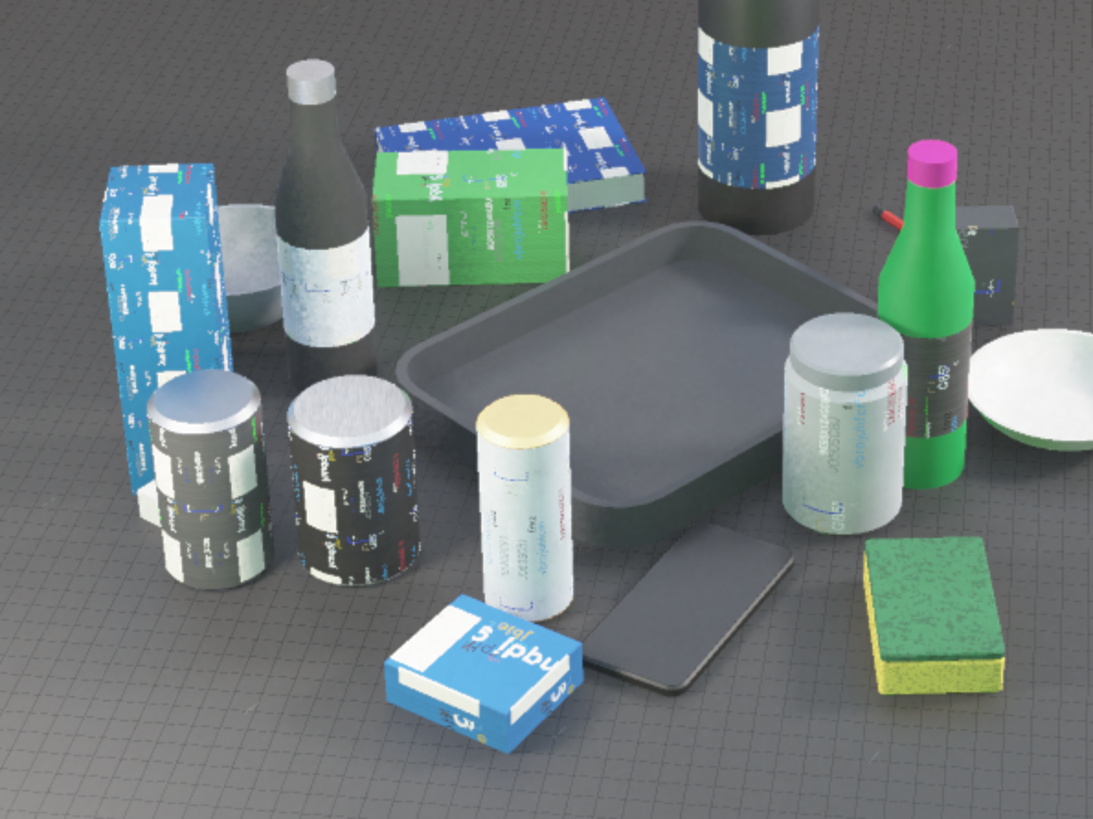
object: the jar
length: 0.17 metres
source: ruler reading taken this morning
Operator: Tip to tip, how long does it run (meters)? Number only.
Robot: 0.17
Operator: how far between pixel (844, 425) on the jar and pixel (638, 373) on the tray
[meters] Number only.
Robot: 0.3
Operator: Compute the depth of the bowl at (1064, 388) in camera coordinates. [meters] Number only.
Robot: 2.31
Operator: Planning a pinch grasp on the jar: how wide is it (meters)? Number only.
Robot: 0.09
